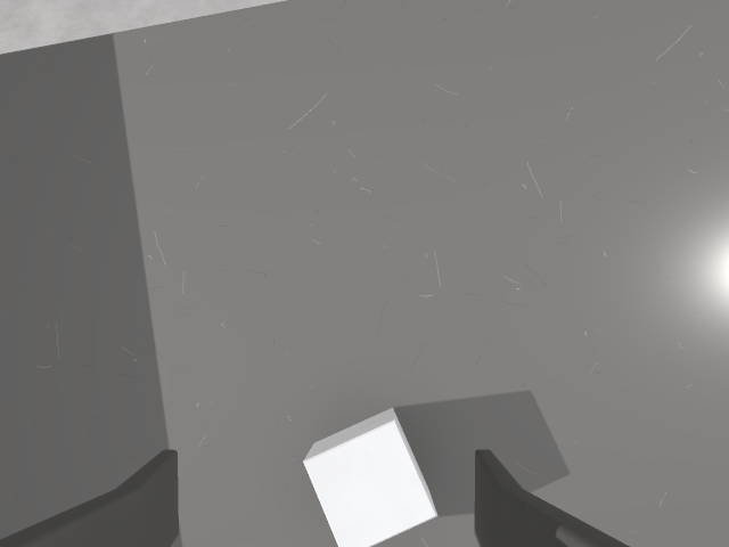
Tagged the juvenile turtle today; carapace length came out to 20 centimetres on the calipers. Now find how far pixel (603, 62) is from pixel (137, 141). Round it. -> 27 centimetres.
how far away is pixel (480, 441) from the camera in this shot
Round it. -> 29 centimetres.
